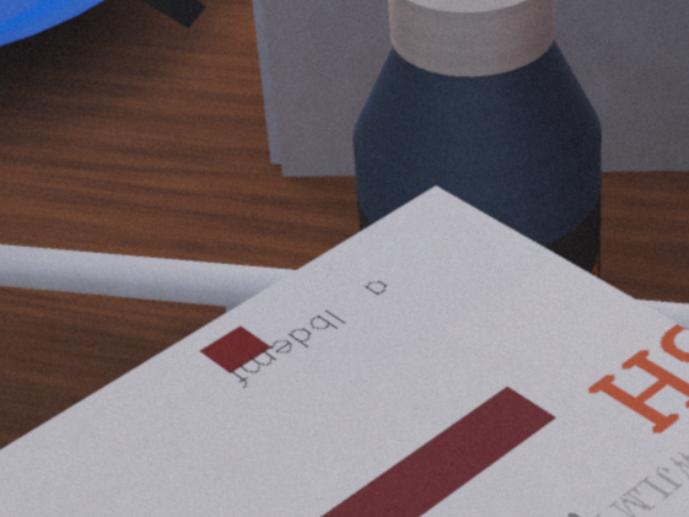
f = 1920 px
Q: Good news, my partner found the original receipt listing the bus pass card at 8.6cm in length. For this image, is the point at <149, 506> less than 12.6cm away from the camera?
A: Nope
